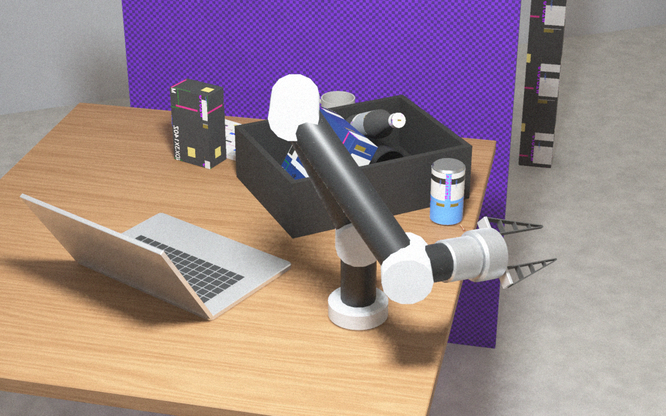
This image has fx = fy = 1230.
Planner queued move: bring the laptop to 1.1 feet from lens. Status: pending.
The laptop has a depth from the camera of 6.8 feet.
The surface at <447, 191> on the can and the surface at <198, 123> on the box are 1.9 feet apart.
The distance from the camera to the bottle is 8.3 feet.
